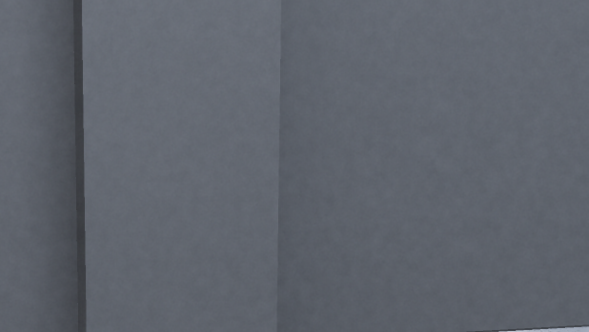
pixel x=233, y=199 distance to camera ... 0.575m
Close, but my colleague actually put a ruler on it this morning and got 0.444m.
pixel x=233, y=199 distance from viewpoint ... 0.444m
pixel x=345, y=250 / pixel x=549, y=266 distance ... 0.051m
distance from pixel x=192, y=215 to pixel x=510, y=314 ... 0.09m
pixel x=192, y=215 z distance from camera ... 0.443m
